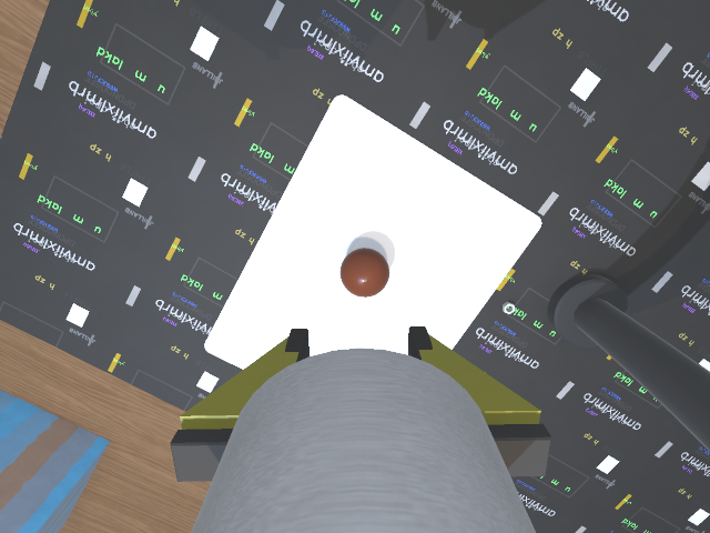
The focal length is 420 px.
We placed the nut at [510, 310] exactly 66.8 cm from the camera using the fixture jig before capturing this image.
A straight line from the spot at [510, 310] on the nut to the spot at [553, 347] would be 10.6 cm long.
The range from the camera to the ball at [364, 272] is 57.8 cm.
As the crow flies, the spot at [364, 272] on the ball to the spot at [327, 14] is 34.5 cm.
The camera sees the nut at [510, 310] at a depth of 66.8 cm.
